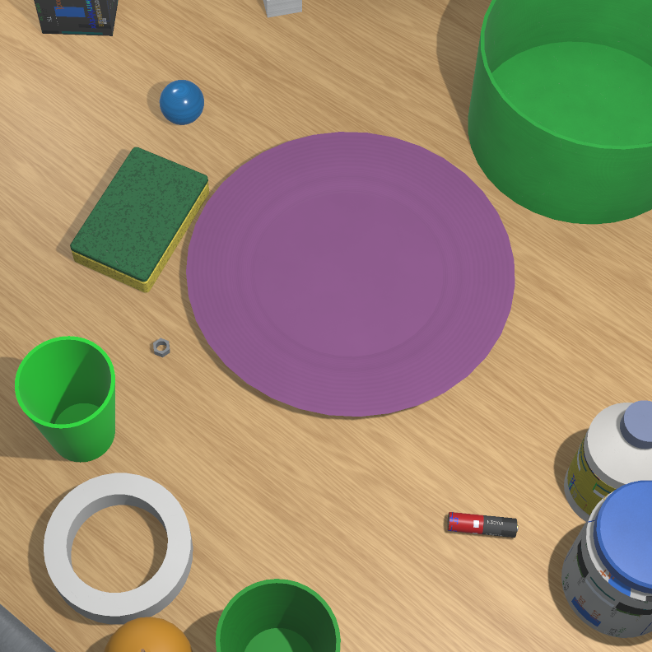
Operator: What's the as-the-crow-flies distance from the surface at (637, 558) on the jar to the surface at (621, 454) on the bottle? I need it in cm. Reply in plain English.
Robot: About 7.8 cm apart.
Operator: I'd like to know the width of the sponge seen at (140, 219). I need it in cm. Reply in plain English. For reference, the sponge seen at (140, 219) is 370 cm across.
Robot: Roughly 7.9 cm. The 370 cm figure must have the wrong number or unit.
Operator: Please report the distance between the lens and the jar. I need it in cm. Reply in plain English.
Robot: I'd estimate 86.8 cm.
